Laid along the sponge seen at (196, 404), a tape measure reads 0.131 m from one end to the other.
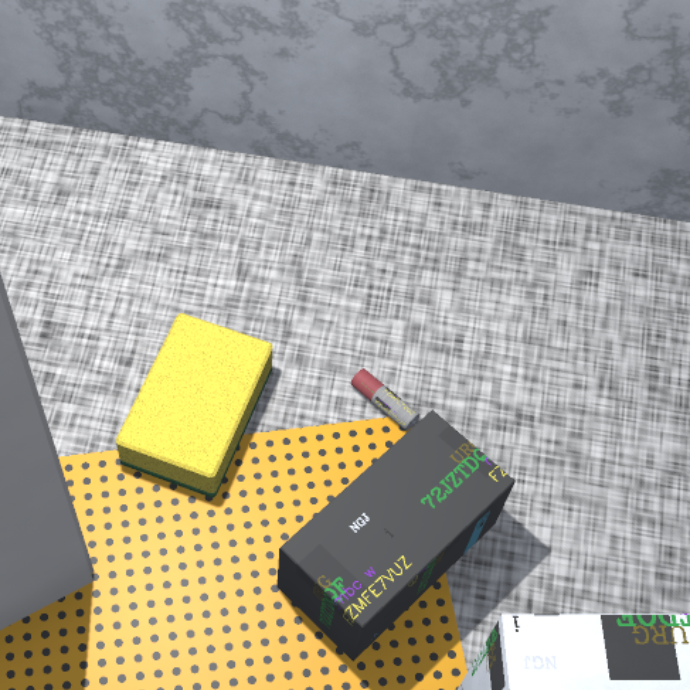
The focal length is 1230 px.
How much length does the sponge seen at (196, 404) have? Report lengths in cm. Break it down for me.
True size ≈ 13.1 cm (given)
So the length is 13.1 cm.
